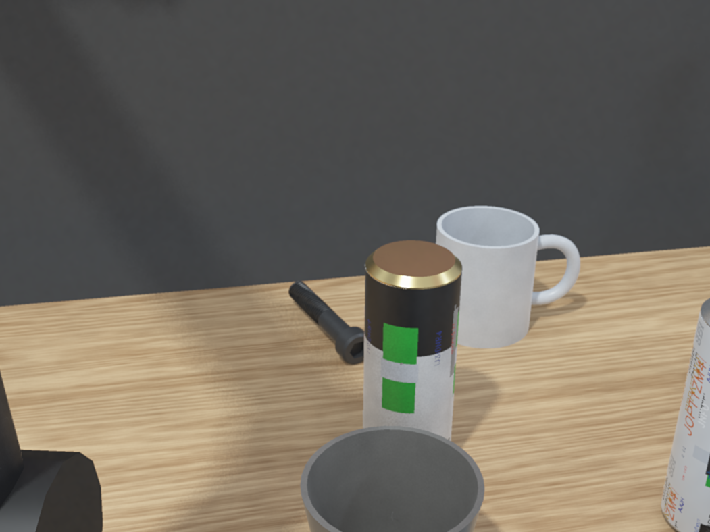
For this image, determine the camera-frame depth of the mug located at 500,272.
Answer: 63.5 cm.
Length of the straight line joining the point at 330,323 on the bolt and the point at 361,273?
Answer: 26.5 cm.
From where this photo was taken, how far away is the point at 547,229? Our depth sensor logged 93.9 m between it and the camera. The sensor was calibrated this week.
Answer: I think there's been a mix-up: it looks like 93.9 cm, not 93.9 m.
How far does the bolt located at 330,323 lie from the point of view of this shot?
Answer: 65.8 cm.
